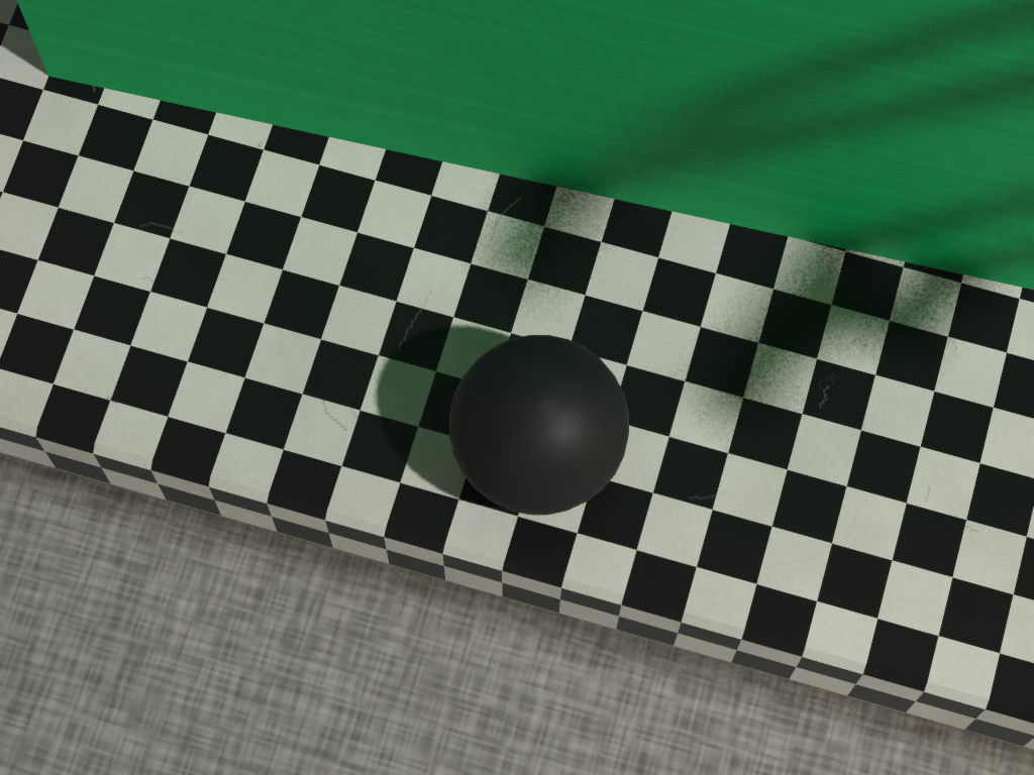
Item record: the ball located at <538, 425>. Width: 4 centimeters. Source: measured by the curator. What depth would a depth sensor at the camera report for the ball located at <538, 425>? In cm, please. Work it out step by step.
Physical size: about 4.0 cm (as stated)
Opposite edges: (449, 424), (628, 424)
Apparent size = 628 - 449 = 179 px
Focal length: about 2330 px
Depth = focal length * physical size / apparent size = 2330 * 4.0 / 179 = 52.1 cm
